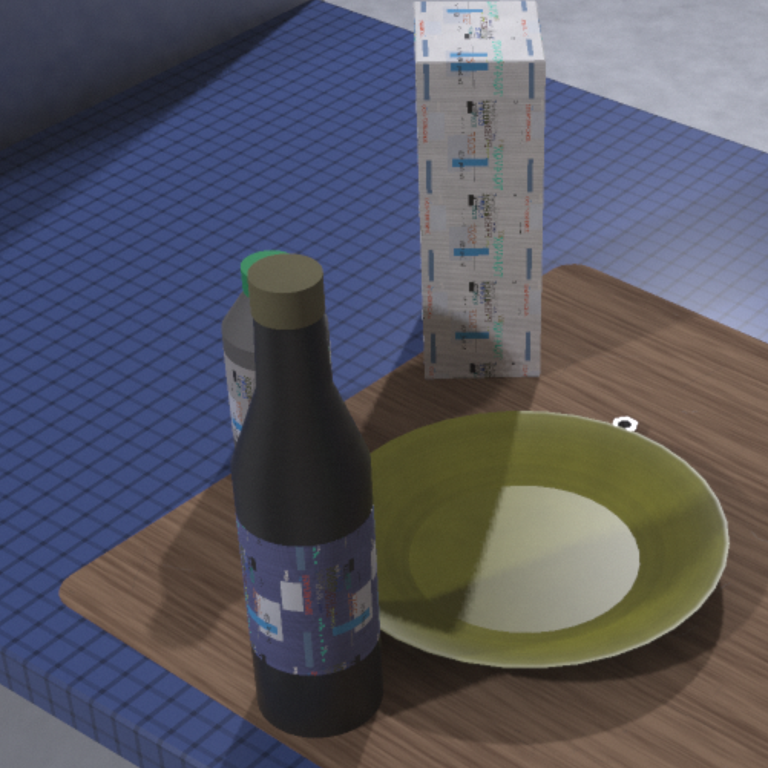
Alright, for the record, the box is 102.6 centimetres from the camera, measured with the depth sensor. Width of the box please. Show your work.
Depth = 102.6 cm (your figure)
Endpoints: (419, 190), (541, 190)
Span in the image = 541 - 419 = 122 px
Focal length ≈ 1890 px
Actual span = depth * span in the image / focal length = 102.6 * 122 / 1890 = 6.6 cm
